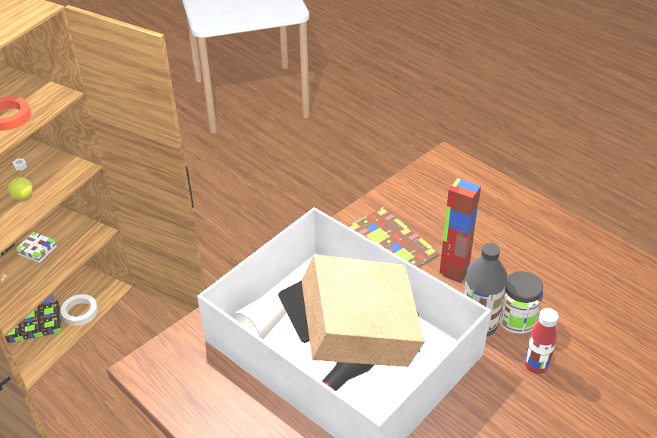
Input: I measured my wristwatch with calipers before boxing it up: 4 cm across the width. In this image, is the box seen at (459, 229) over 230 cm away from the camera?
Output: No.
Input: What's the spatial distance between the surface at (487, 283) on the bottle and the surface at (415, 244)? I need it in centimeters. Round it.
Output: 28
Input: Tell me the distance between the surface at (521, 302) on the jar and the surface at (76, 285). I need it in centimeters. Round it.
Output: 171
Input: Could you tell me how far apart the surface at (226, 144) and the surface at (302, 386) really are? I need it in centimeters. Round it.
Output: 204
